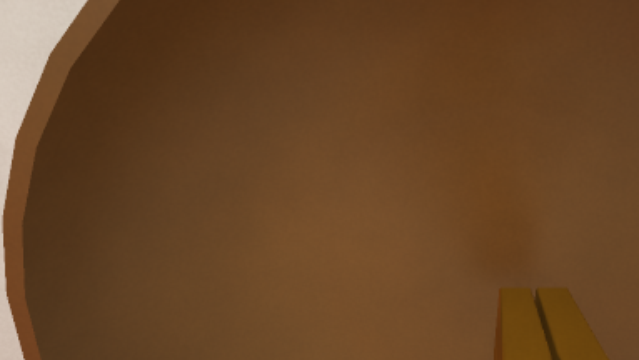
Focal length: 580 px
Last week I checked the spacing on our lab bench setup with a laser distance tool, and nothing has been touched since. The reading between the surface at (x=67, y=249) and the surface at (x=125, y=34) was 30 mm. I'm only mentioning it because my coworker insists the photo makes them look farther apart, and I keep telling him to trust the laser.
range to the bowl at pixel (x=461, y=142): 83 mm
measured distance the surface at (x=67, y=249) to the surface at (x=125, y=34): 30 mm
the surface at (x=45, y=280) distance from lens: 76 mm
